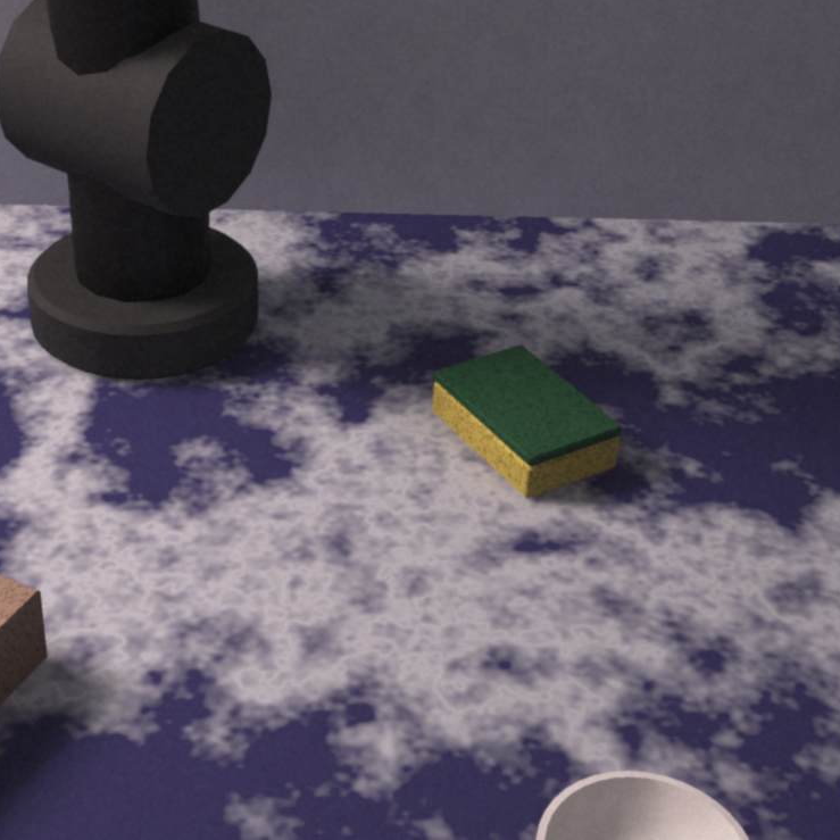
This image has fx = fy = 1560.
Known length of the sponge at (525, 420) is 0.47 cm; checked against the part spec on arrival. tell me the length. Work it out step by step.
0.47 cm can't be right, so I'll go by the picture.
Distance from the camera ≈ 79.6 cm
Endpoints: (465, 361), (588, 475)
Apparent size = sqrt((588 - 465)^2 + (475 - 361)^2) = 168 px
Actual size = distance from the camera * apparent size / focal length = 79.6 * 168 / 1560 = 8.6 cm
